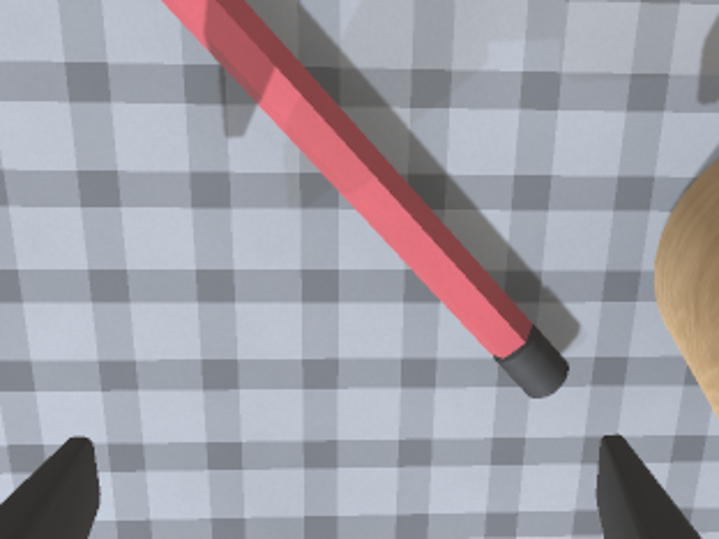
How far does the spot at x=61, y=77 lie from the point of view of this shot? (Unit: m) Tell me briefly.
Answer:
Approximately 0.193 m.
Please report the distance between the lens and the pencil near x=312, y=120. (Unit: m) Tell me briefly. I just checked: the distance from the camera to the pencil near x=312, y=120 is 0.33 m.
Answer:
Depth: 0.33 m.
